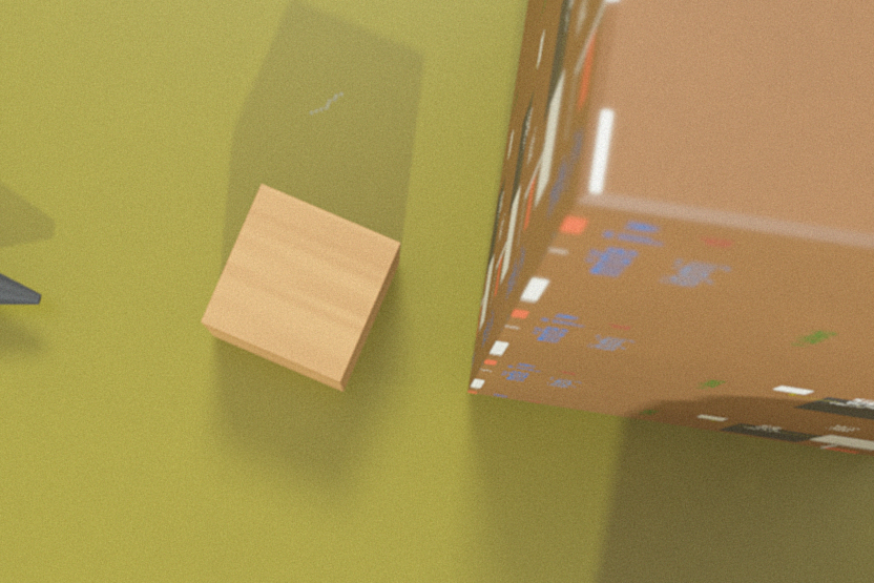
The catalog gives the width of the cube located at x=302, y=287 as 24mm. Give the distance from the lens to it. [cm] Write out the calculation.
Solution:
Real span = 2.4 cm, as given
Edge pixels: (230, 256), (374, 318)
Span in pixels = sqrt((374 - 230)^2 + (318 - 256)^2) = 157 px
Focal length: about 2050 px
Distance = focal length * real span / span in pixels = 2050 * 2.4 / 157 = 31.3 cm
